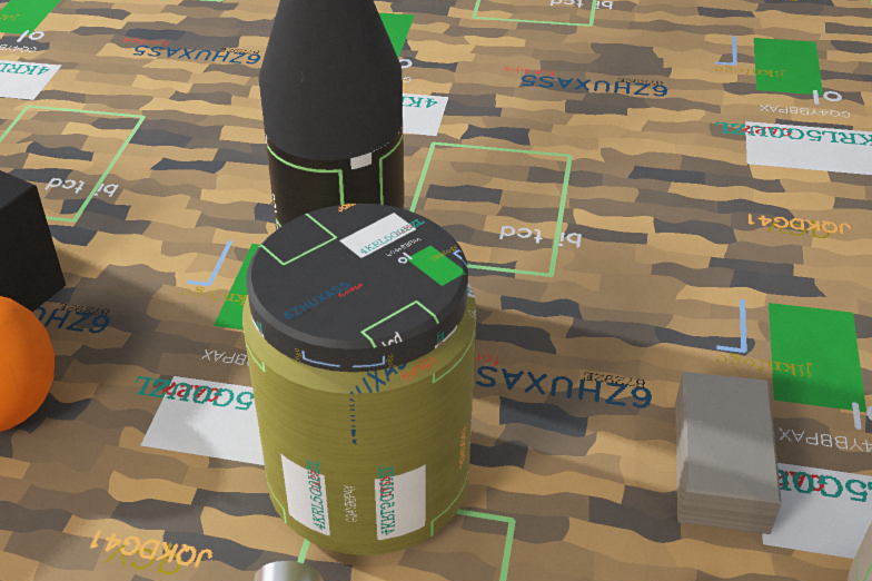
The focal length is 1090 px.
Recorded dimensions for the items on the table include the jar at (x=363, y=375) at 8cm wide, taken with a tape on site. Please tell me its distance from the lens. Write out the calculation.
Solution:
Actual span = 8.0 cm (your figure)
Endpoints: (251, 379), (473, 379)
Span in the image = 473 - 251 = 222 px
Distance from the camera = focal length * actual span / span in the image = 1090 * 8.0 / 222 = 39.3 cm
